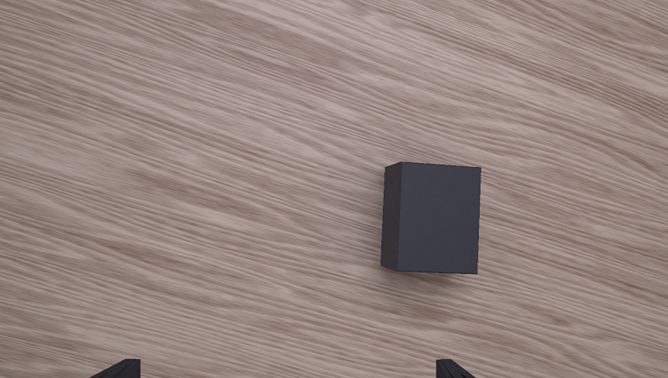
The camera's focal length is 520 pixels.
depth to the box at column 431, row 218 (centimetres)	29.5
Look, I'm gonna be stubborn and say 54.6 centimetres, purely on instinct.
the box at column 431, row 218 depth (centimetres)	29.5
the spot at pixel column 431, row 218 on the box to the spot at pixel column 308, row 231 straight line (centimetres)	7.5
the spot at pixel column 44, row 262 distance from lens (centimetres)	29.4
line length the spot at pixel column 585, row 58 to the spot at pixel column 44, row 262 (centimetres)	36.3
